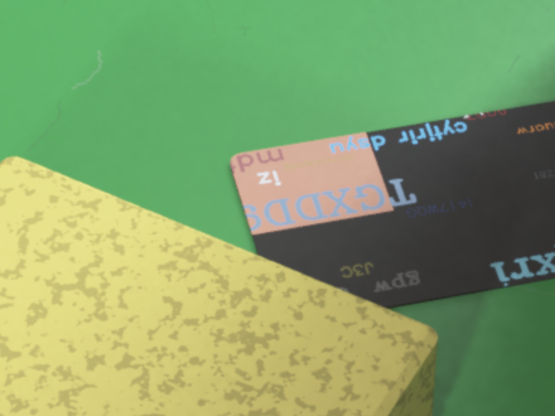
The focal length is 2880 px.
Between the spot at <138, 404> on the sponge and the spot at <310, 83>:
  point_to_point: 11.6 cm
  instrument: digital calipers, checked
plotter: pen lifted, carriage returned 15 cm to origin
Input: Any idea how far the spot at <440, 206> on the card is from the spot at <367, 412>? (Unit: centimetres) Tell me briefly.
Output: 8.3 cm
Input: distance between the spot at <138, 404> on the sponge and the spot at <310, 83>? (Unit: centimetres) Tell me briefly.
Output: Straight line: 11.6 cm.
